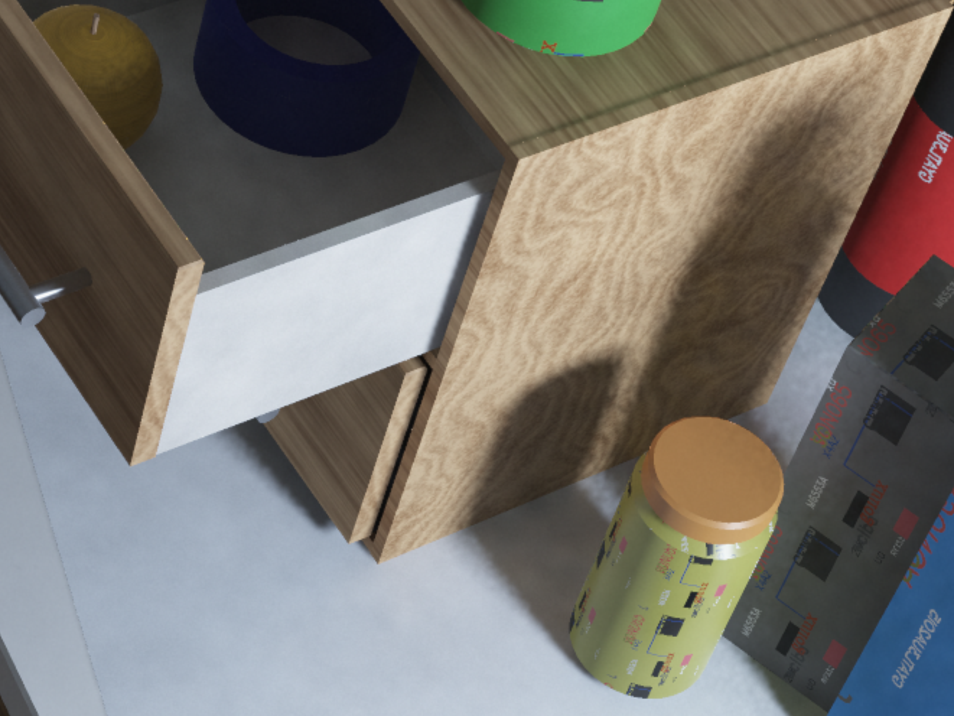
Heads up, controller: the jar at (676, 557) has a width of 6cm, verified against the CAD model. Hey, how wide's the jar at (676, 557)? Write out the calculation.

True size ≈ 6.0 cm (as stated)
There's nothing to calculate: the width is 6.0 cm.
